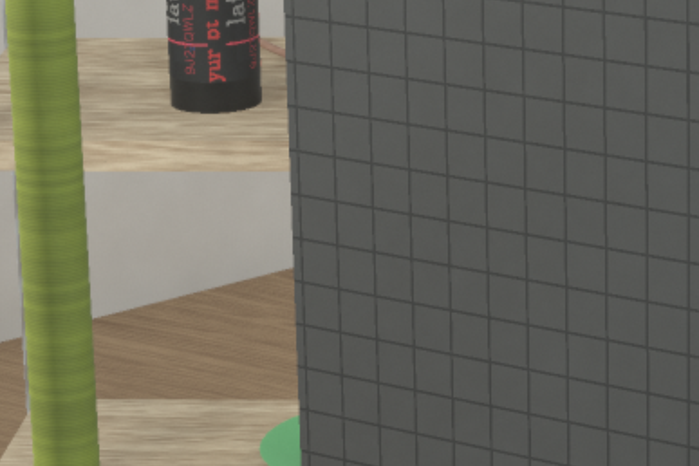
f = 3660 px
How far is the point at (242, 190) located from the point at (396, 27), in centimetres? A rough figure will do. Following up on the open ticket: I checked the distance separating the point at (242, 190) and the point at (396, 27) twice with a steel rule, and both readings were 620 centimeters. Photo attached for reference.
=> 620
